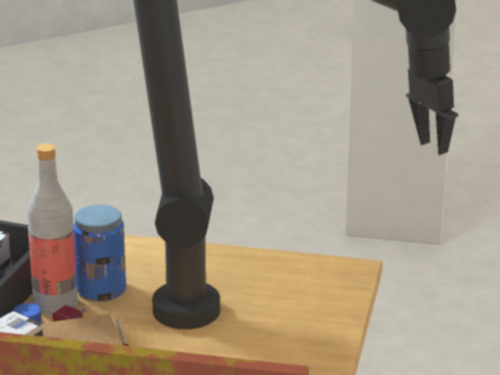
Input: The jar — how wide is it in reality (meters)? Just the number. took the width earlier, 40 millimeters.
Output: 0.04
